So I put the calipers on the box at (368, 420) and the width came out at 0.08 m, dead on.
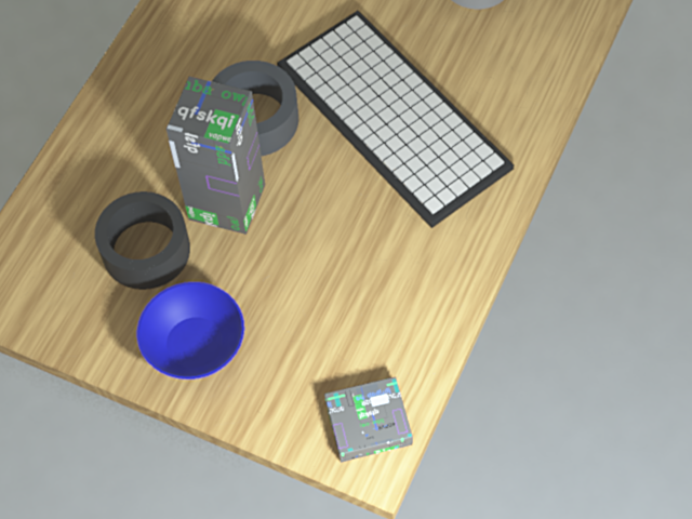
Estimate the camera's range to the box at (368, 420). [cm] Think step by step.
Physical size ≈ 8.0 cm (your figure)
Opposite edges: (332, 428), (405, 410)
Apparent size = sqrt((405 - 332)^2 + (428 - 410)^2) = 75 px
Focal length ≈ 1420 px
Distance from the camera = focal length * physical size / apparent size = 1420 * 8.0 / 75 = 151.5 cm
